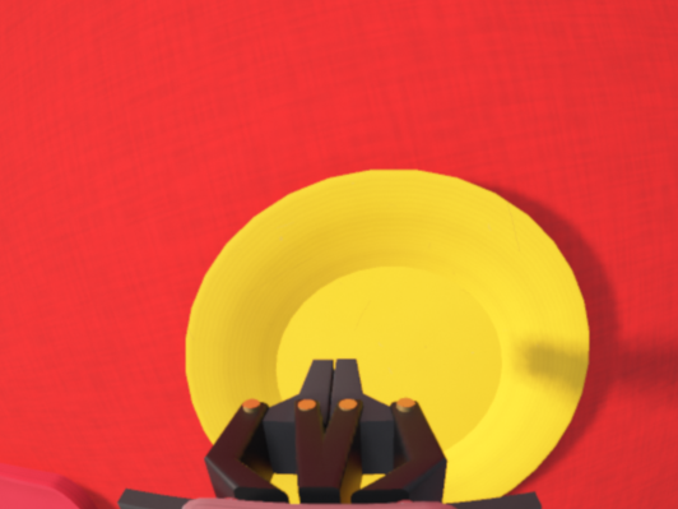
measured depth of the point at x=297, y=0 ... 0.16 meters
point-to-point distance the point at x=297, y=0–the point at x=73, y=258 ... 0.17 meters
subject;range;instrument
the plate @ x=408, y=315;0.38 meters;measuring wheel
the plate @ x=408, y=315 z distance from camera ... 0.38 meters
